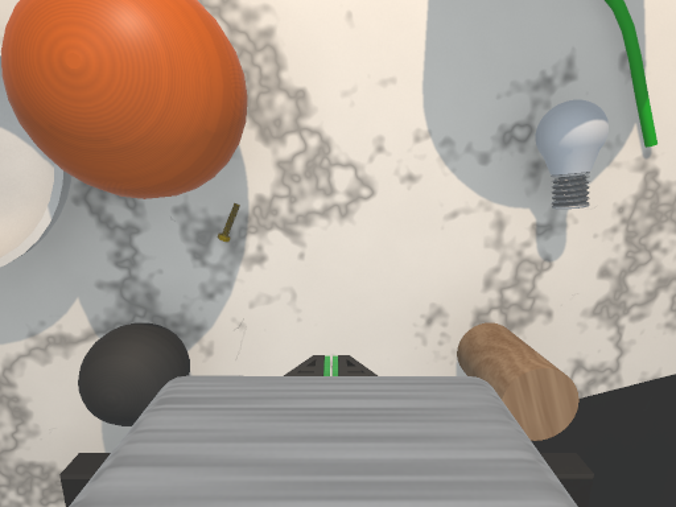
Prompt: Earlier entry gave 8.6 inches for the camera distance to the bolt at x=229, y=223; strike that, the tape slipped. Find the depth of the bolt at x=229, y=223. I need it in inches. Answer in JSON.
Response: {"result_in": 6.2}

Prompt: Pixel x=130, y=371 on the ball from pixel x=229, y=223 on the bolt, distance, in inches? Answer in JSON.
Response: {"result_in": 2.6}

